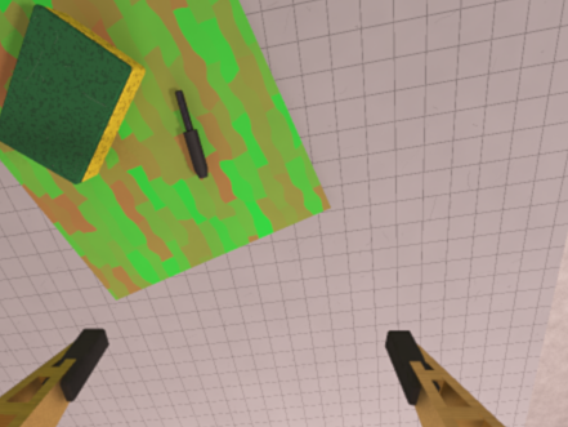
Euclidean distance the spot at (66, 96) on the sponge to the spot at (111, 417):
38.8cm
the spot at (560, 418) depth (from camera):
156cm
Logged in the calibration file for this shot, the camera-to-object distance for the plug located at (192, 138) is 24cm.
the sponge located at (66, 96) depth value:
20.9cm
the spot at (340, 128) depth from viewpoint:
25.3cm
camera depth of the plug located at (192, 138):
24cm
